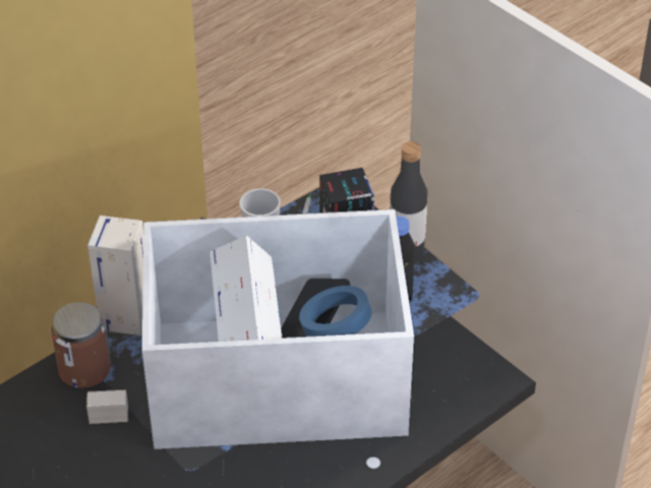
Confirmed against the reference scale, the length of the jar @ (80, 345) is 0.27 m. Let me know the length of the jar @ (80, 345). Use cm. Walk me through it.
Physical size = 27.0 cm, as given
No estimate is needed, so the answer is 27.0 cm.
